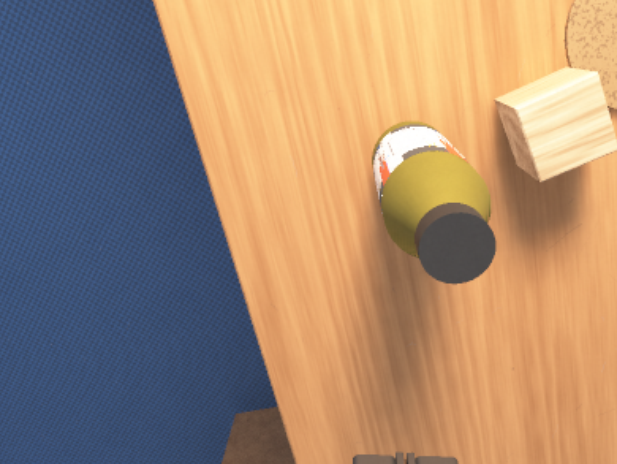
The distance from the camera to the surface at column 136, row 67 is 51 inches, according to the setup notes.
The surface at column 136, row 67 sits 51 inches from the camera.
